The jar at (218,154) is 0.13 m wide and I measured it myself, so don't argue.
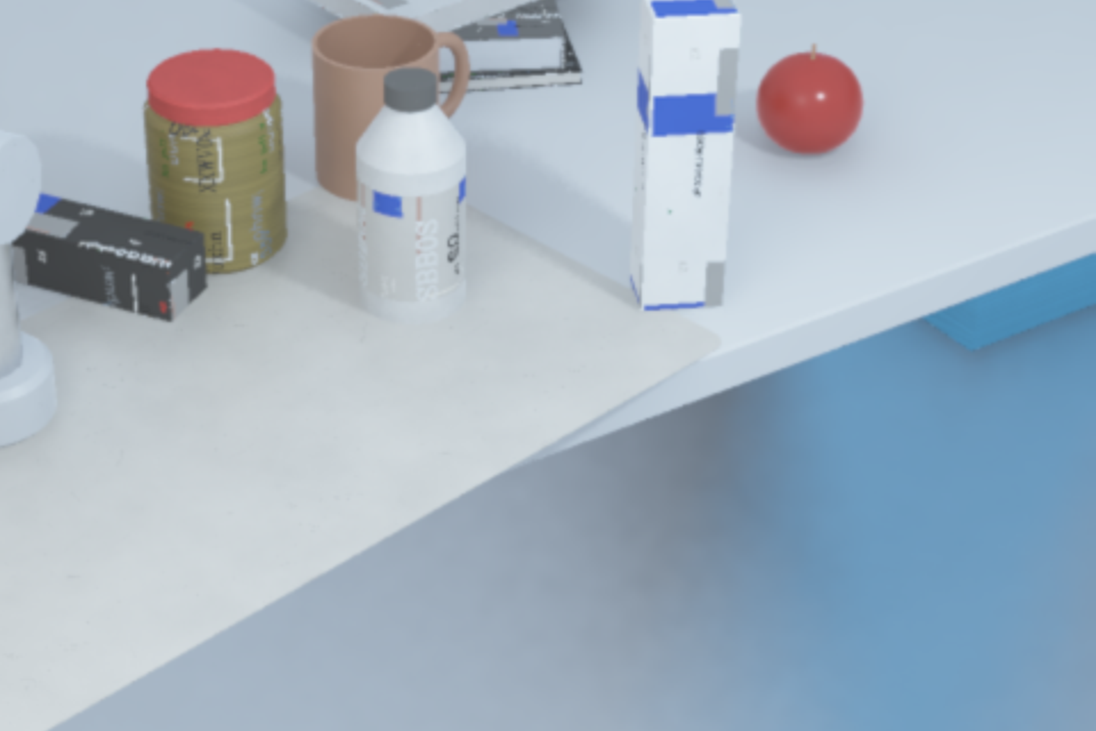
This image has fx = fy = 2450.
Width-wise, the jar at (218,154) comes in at 0.13 m.
